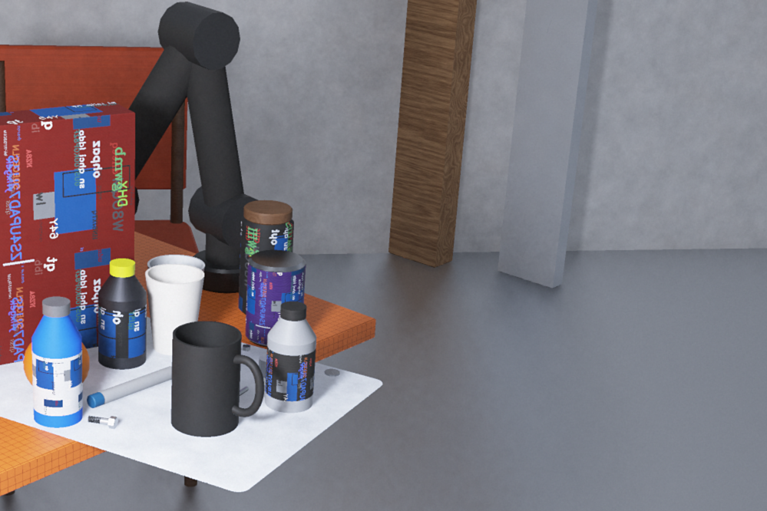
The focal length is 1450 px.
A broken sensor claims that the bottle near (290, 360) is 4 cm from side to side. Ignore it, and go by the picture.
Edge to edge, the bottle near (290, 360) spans 6 cm.
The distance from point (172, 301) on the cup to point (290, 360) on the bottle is 20 cm.
